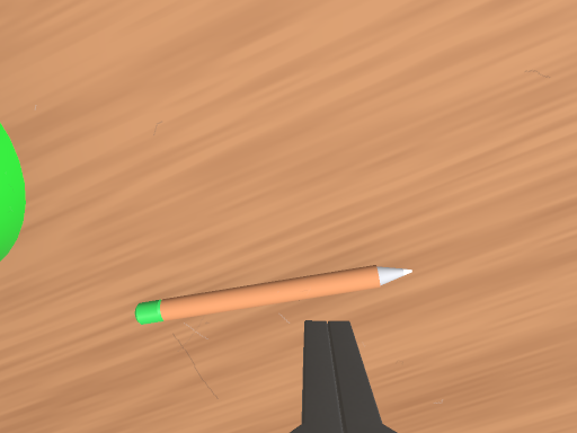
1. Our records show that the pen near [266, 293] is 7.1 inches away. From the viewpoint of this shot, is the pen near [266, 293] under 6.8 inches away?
no
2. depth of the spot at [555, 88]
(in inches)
6.2 inches from the camera.
